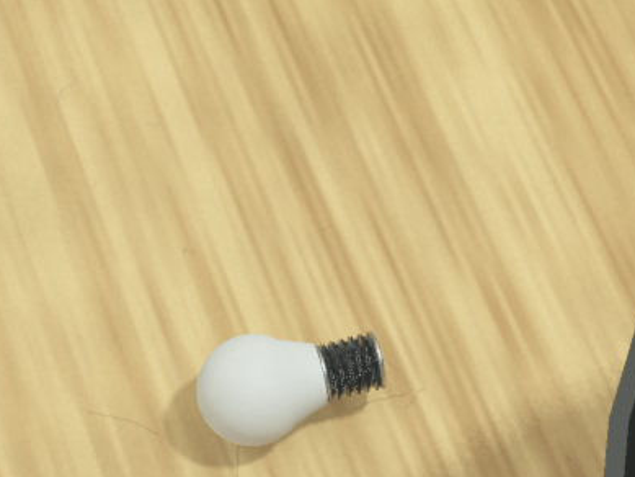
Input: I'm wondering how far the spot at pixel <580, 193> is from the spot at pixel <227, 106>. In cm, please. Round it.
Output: 8 cm
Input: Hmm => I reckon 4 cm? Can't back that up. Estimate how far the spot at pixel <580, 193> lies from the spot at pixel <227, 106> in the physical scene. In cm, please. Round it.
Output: 8 cm
